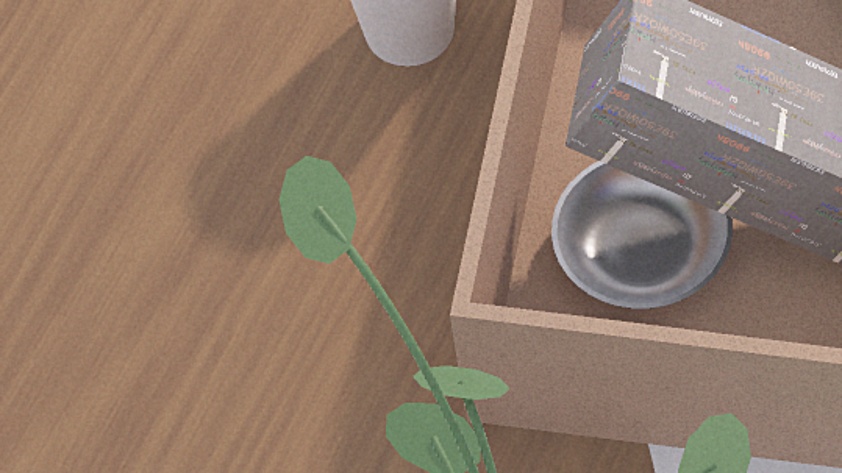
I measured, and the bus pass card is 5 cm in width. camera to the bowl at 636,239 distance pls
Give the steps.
True size ≈ 9.4 cm
Endpoints: (555, 211), (712, 278)
Size in the image = √((712 − 555)² + (278 − 211)²) = 171 px
Focal length ≈ 3320 px
Distance = focal length × true size ÷ size in the image = 3320 × 9.4 ÷ 171 = 182.5 cm
